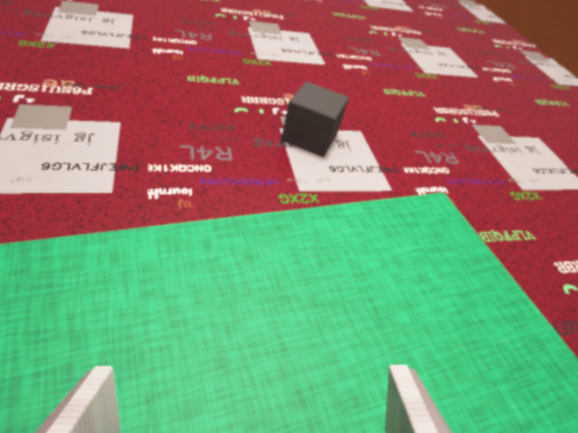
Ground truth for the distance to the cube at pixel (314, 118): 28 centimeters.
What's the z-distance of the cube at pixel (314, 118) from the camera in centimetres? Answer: 28
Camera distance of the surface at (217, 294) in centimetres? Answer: 20.2
